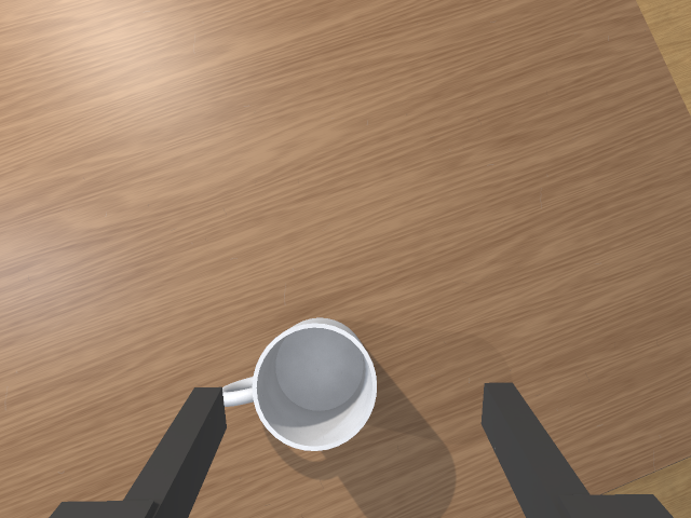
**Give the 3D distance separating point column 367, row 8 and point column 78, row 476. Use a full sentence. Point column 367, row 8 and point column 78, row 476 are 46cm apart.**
Taking depth into account, point column 367, row 8 and point column 78, row 476 are 46cm apart.

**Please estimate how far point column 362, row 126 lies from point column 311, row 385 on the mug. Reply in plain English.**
Straight-line distance, point column 311, row 385 on the mug to point column 362, row 126: 22.3cm.

